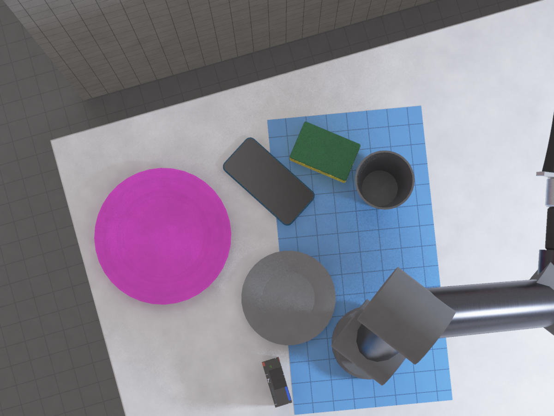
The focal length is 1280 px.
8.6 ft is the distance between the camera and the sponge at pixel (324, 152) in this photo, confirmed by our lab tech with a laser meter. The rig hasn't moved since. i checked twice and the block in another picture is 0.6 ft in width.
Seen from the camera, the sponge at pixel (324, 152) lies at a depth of 8.6 ft.
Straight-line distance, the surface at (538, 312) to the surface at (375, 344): 0.9 ft.
